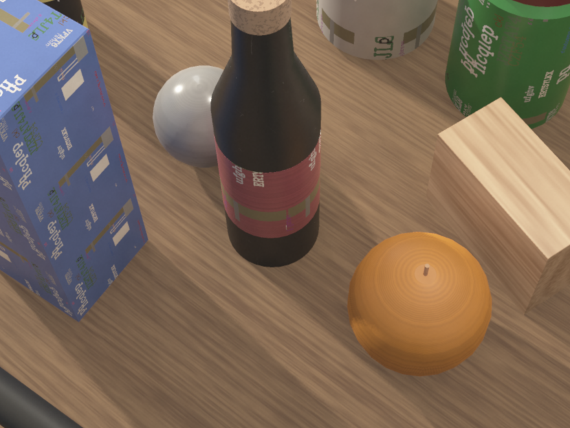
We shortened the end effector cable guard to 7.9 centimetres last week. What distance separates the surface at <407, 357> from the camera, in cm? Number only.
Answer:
58.6
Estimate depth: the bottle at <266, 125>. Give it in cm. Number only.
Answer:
54.2
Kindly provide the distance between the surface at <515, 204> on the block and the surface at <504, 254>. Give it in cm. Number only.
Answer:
4.1
